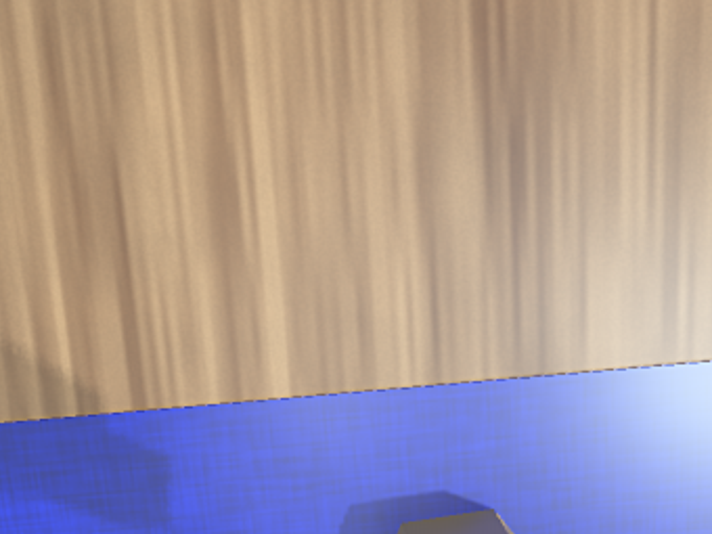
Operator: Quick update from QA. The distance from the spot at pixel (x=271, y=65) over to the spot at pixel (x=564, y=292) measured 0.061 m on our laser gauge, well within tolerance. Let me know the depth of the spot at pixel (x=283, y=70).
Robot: Depth: 0.141 m.
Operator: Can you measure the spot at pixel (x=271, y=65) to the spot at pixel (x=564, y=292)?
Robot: 0.061 m
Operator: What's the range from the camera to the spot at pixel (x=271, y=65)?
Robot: It's 0.141 m away.
